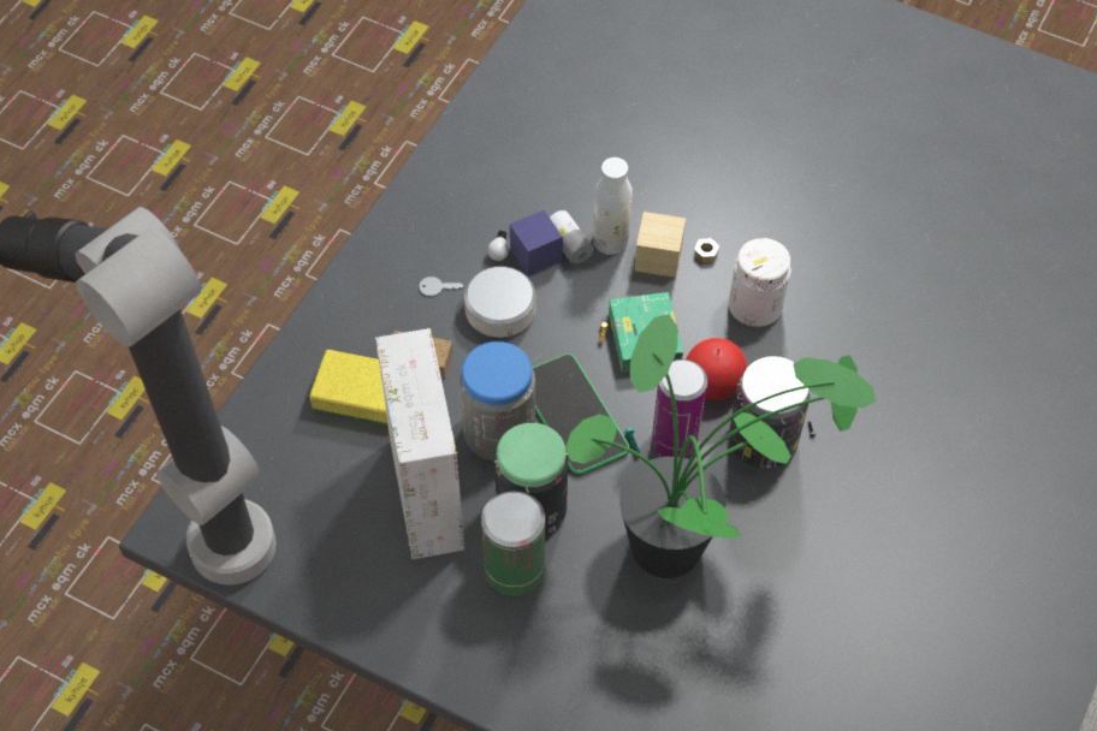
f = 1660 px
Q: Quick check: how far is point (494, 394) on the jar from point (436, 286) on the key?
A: 28 cm
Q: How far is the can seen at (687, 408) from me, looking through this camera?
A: 180 cm
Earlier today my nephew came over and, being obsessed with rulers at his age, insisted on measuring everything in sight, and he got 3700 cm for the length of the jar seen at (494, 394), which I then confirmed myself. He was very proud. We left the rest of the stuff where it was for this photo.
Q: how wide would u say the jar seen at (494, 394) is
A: 8 cm
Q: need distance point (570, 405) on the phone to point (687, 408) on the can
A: 18 cm
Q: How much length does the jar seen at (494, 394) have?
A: Roughly 12 cm. The 3700 cm figure must have the wrong number or unit.
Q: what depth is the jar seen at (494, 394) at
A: 178 cm
